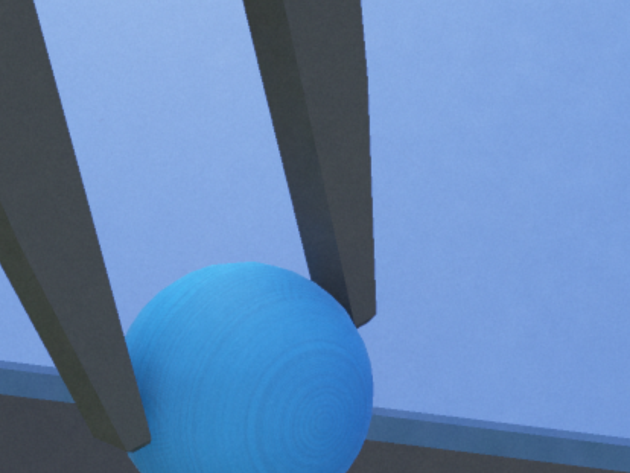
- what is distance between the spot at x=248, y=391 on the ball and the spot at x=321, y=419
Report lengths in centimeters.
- Just about 2 cm.
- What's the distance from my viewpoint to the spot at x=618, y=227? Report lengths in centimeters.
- Looks like 76.4 cm.
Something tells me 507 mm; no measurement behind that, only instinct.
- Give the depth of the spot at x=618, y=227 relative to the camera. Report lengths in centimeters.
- Estimated at 76.4 cm.
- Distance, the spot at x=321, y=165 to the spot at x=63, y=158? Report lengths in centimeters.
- Estimated: 7.7 cm.
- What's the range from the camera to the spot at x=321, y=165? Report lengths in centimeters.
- The spot at x=321, y=165 sits about 57.5 cm away.
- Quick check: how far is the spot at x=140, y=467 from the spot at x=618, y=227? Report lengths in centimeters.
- Approximately 24.9 cm.
